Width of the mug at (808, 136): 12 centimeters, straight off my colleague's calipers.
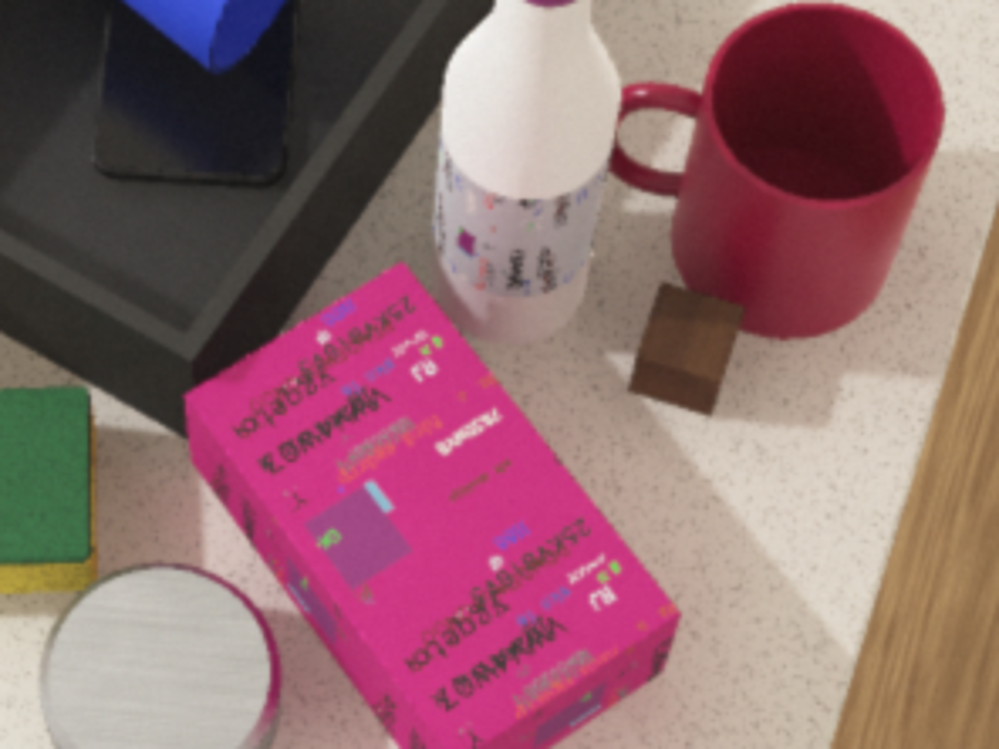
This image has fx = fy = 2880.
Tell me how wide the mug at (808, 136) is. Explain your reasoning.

True size: about 12.0 cm (as stated)
So the width is 12.0 cm.
